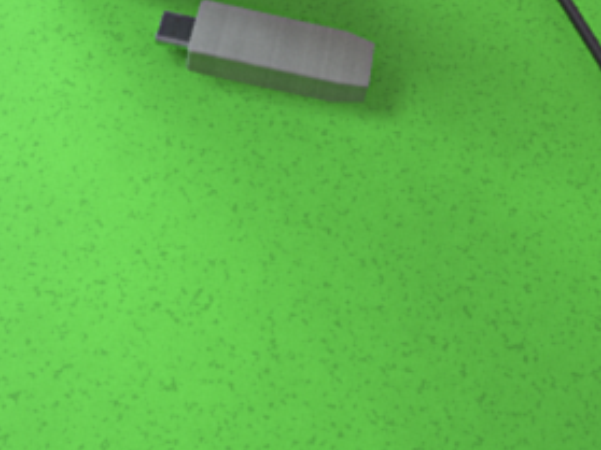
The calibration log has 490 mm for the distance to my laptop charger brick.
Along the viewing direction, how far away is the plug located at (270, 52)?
190 mm
